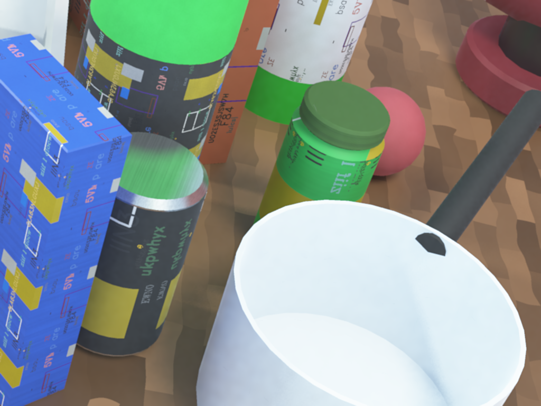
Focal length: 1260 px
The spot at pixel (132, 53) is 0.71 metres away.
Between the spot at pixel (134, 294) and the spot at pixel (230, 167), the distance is 0.23 metres.
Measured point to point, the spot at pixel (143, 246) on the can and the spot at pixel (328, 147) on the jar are 0.16 metres apart.
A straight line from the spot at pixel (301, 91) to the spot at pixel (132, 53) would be 0.27 metres long.
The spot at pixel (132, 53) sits 0.71 metres from the camera.
